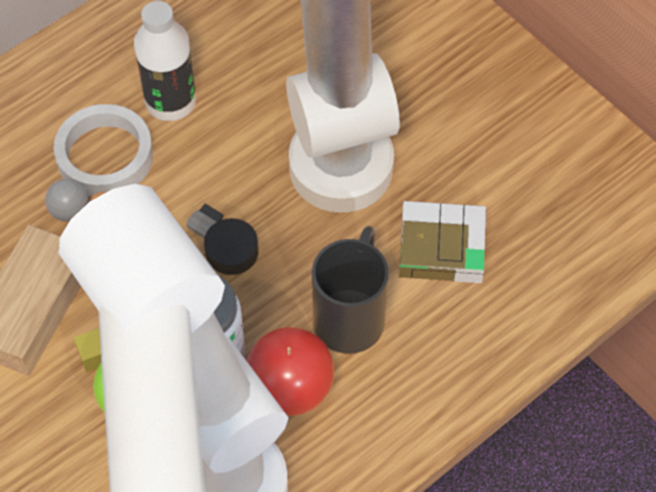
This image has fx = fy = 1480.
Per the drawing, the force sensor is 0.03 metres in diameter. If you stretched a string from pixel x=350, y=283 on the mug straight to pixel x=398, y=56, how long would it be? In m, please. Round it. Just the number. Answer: 0.3
